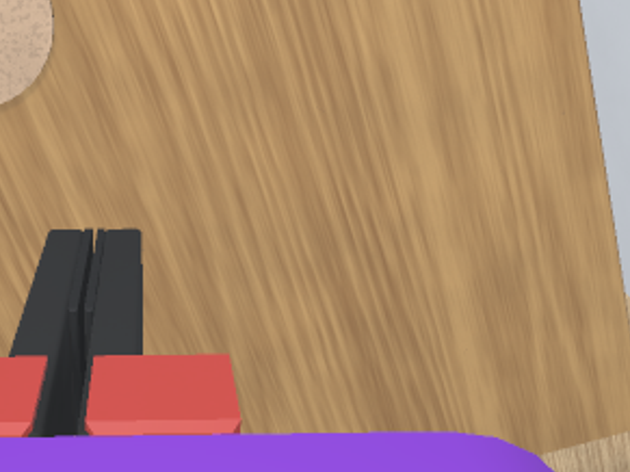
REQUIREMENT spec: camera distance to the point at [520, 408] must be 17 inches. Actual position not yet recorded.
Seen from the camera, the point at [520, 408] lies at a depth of 19.9 inches.
